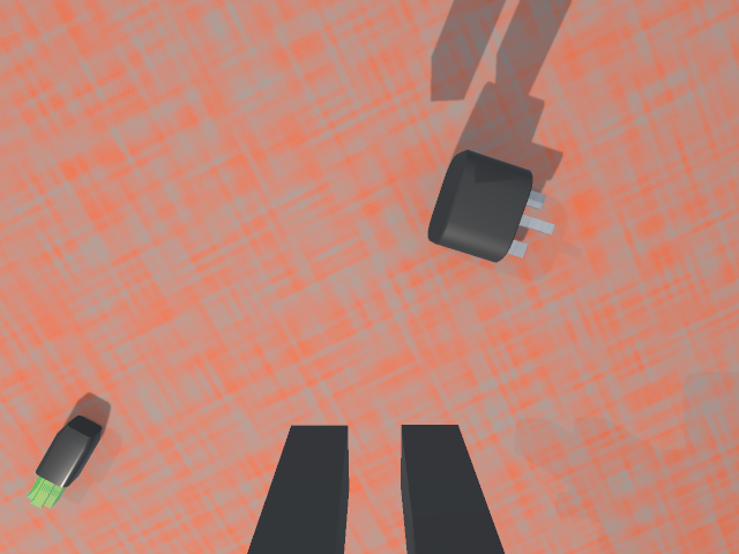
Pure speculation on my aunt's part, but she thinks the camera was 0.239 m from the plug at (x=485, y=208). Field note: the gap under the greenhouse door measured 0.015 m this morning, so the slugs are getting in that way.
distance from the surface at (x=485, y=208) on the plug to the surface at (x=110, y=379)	0.184 m
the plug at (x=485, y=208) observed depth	0.167 m
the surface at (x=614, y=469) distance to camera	0.226 m
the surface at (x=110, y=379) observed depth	0.209 m
